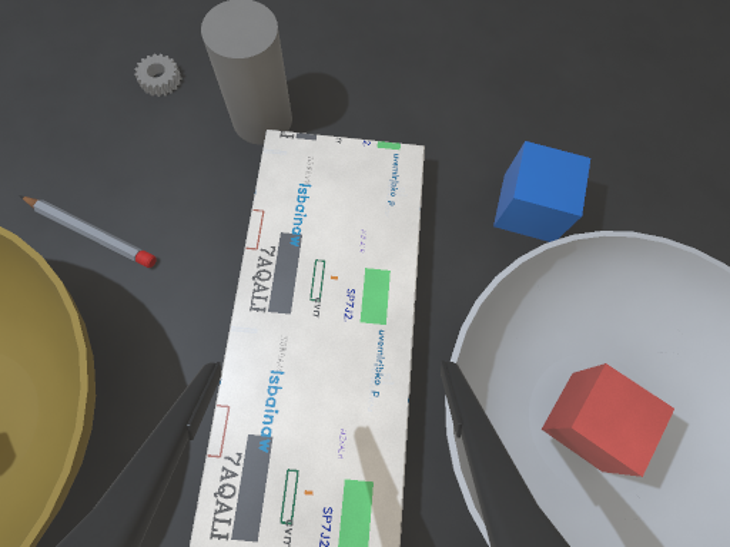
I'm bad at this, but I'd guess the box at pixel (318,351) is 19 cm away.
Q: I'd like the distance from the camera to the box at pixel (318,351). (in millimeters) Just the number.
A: 261
